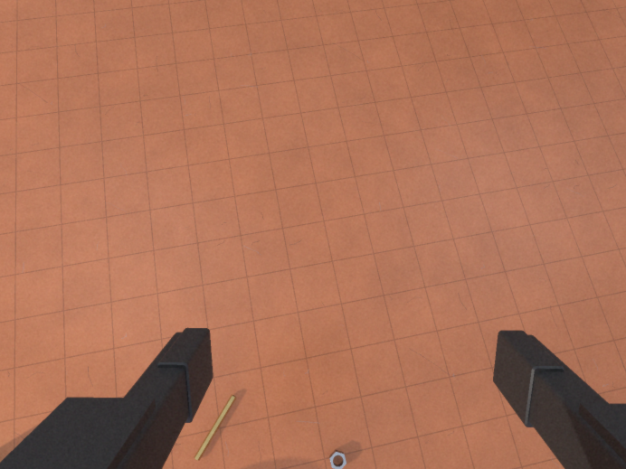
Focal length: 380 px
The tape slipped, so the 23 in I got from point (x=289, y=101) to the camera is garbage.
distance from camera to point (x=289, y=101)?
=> ~16.7 in
